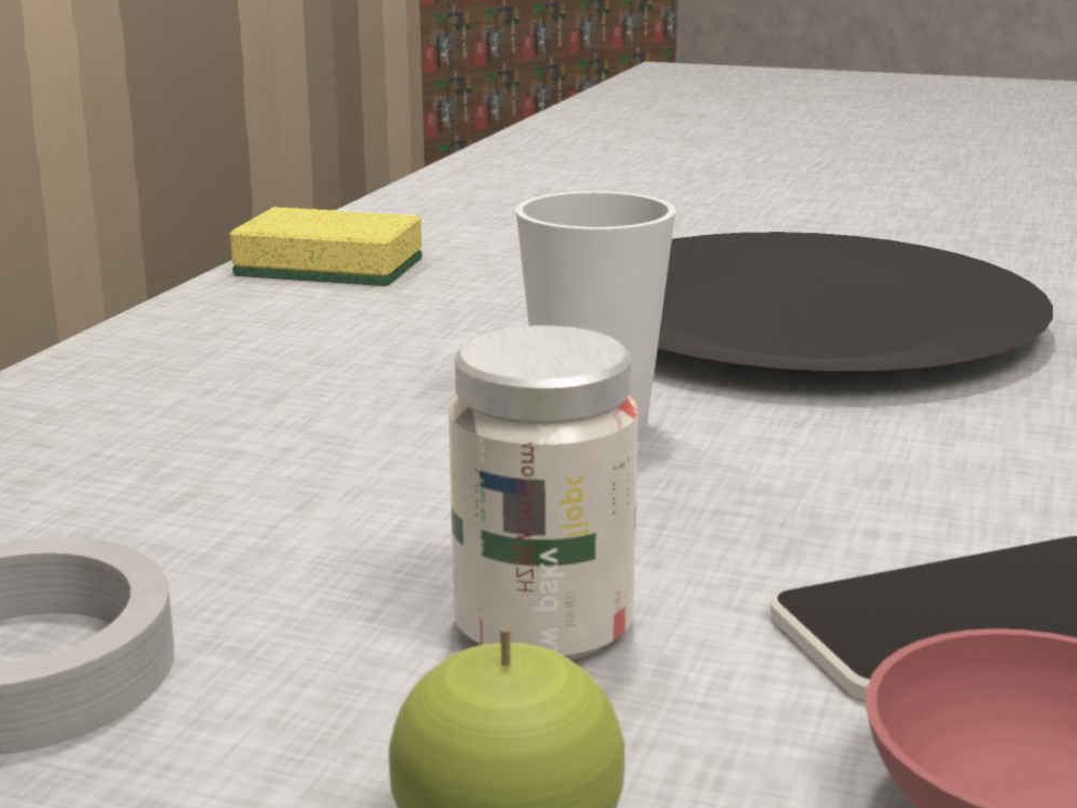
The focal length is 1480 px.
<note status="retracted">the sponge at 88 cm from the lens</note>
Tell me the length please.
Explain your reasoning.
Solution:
Depth ≈ 94.4 cm
Edge pixels: (230, 240), (421, 251)
Span in the image = √((421 − 230)² + (251 − 240)²) = 191 px
Physical span = depth × span in the image ÷ focal length = 94.4 × 191 ÷ 1480 = 12.2 cm
